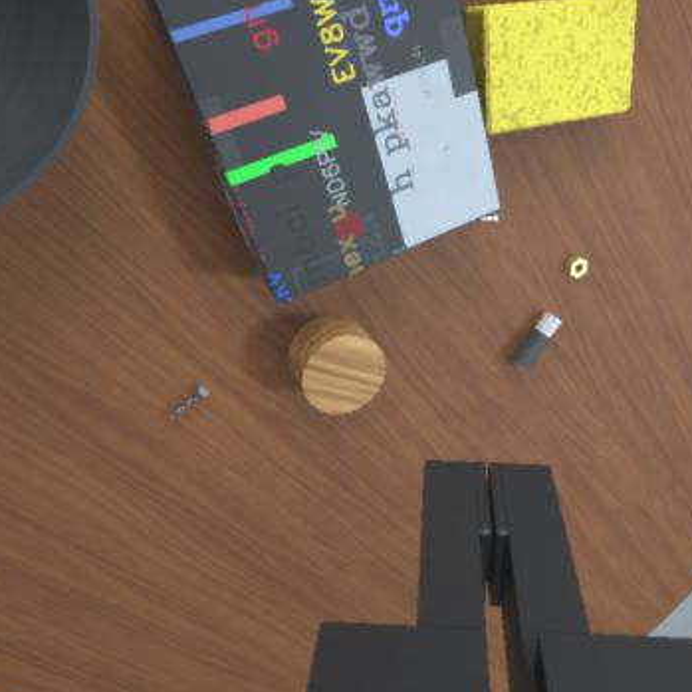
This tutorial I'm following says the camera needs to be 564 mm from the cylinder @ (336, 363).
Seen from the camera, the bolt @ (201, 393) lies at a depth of 405 mm.
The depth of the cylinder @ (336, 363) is 396 mm.
